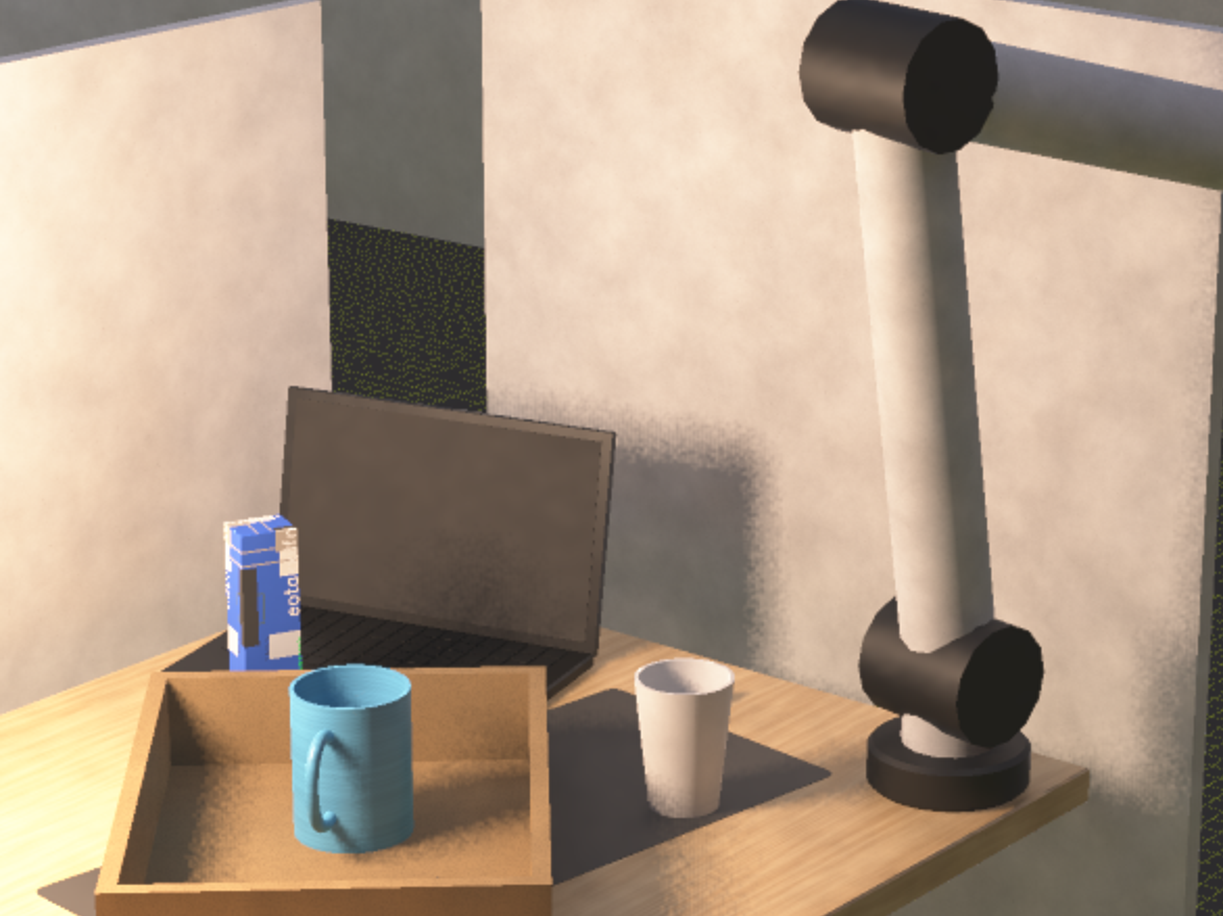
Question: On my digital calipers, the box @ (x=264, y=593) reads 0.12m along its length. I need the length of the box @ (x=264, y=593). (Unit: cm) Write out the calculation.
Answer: Physical span ≈ 12.0 cm (as stated)
Answer: 12.0 cm
